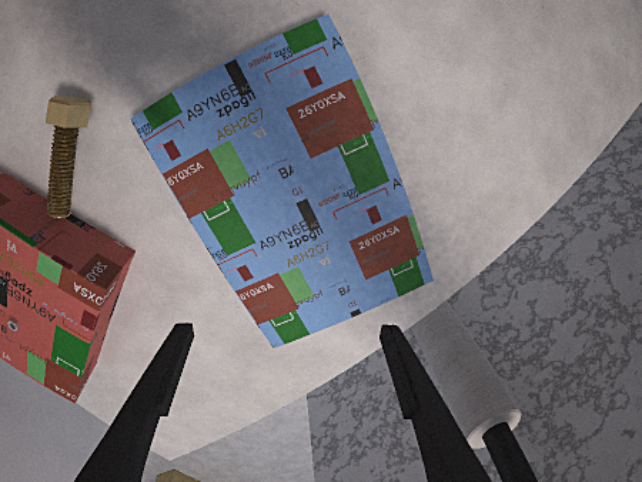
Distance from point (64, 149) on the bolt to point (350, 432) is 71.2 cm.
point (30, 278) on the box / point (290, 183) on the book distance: 20 cm.
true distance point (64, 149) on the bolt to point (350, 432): 71.2 cm.
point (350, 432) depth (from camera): 65.5 cm.
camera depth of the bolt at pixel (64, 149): 18.2 cm.
